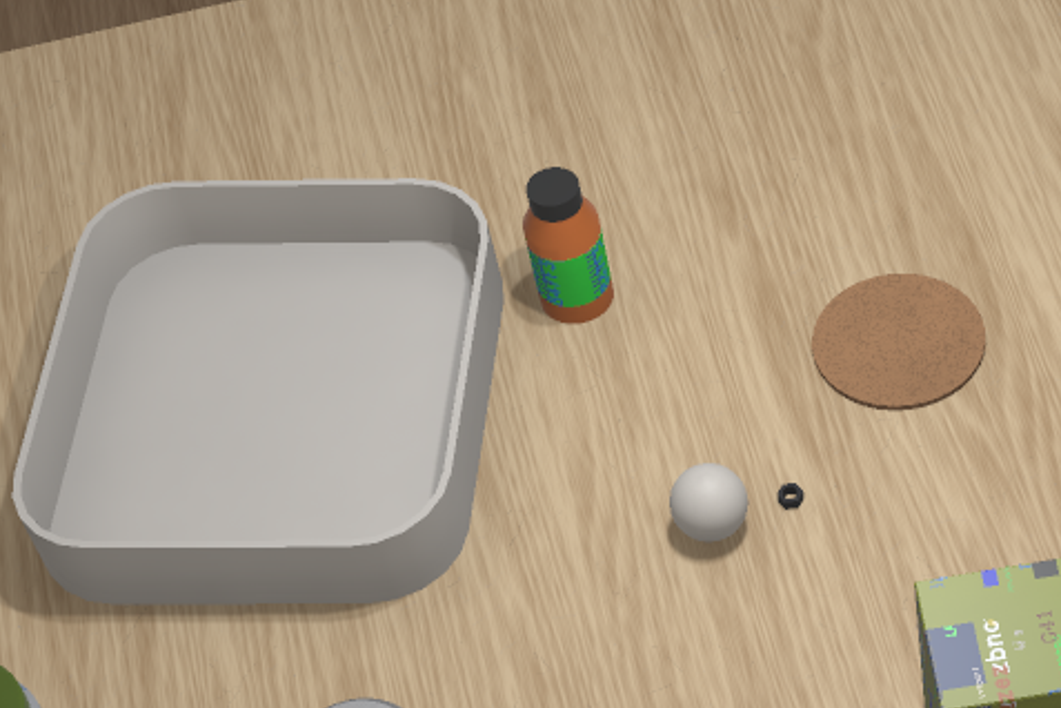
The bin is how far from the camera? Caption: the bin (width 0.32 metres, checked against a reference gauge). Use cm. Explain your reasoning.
Actual span = 32.0 cm (given)
Opposite edges: (38, 390), (488, 390)
Apparent span = 488 − 38 = 450 px
Focal length ≈ 2710 px
Distance = focal length × actual span / apparent span = 2710 × 32.0 / 450 = 192.7 cm
